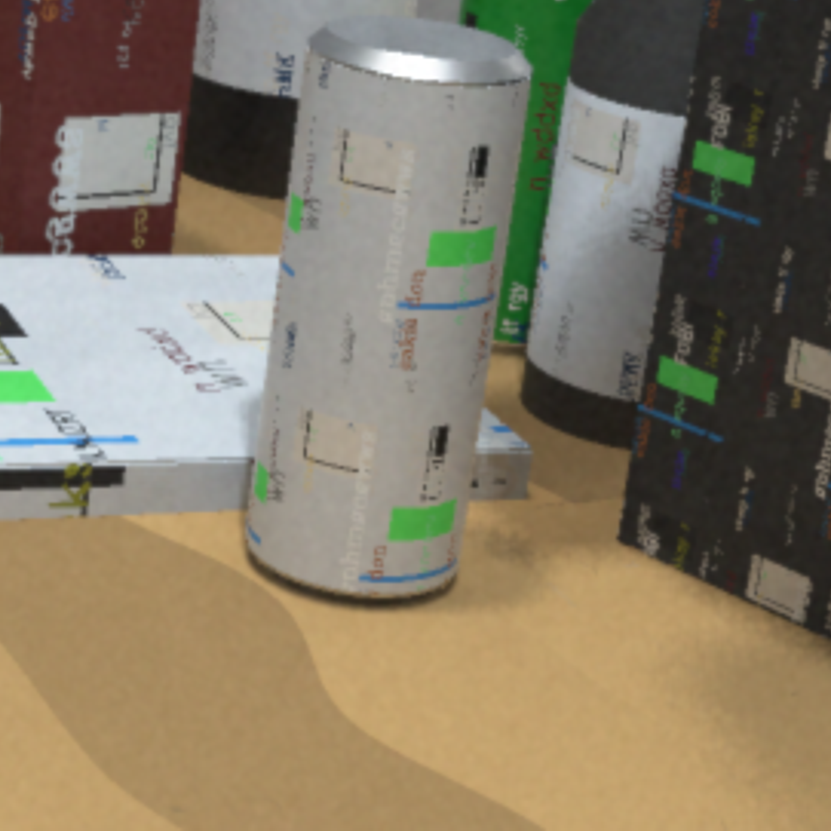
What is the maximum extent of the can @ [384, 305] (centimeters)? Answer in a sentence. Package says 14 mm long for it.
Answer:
14 mm can't be right. It looks like about 13.9 centimeters.
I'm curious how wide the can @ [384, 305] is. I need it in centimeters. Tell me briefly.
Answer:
roughly 5 centimeters
